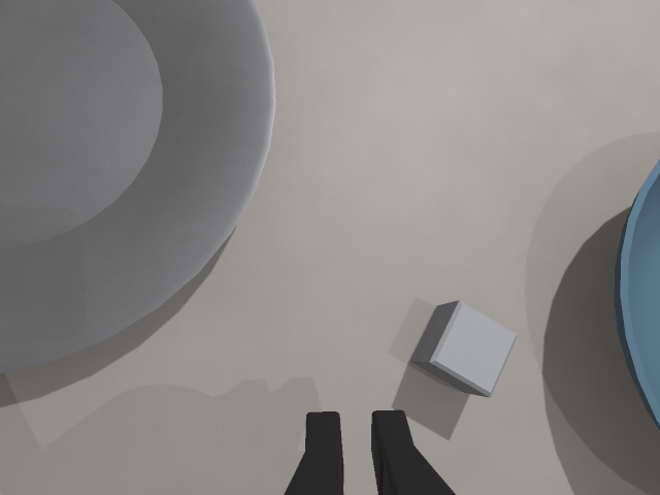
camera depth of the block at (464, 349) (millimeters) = 172
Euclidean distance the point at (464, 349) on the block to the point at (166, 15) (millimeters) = 172
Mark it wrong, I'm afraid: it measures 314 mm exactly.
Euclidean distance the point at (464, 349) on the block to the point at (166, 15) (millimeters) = 314
